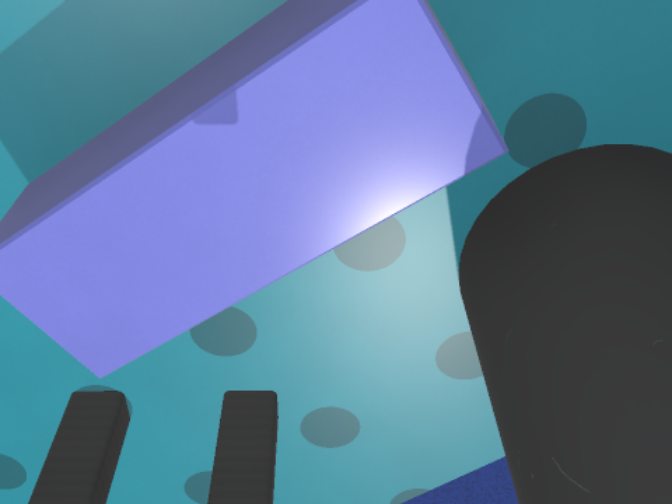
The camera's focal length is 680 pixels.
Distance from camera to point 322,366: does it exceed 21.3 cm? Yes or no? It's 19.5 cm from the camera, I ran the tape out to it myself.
No
